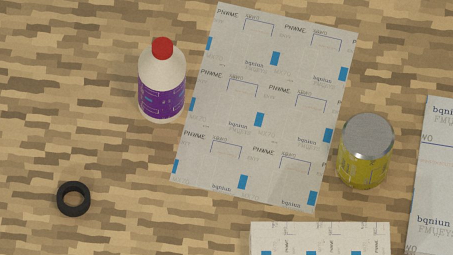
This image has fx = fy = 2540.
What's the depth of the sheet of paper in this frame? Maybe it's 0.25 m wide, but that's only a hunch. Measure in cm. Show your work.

Actual span ≈ 20.9 cm
Opposite edges: (194, 89), (335, 124)
Span in pixels = √((335 − 194)² + (124 − 89)²) = 145 px
Depth = focal length × actual span ÷ span in pixels = 2540 × 20.9 ÷ 145 = 366.1 cm
